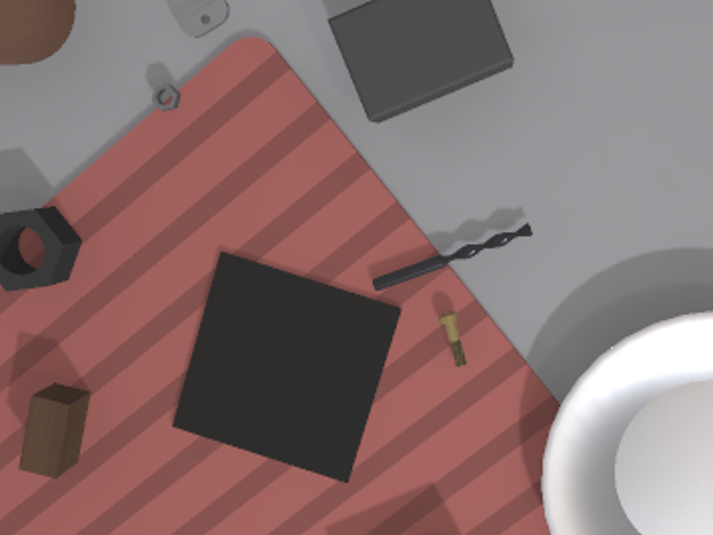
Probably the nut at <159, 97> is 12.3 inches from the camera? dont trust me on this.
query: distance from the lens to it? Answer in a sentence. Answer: Seen from the camera, the nut at <159, 97> lies at a depth of 14.3 inches.
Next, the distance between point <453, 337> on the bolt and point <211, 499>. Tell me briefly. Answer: Point <453, 337> on the bolt and point <211, 499> are 5.2 inches apart.
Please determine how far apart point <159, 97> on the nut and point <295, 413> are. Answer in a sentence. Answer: From point <159, 97> on the nut to point <295, 413> it is 5.7 inches.
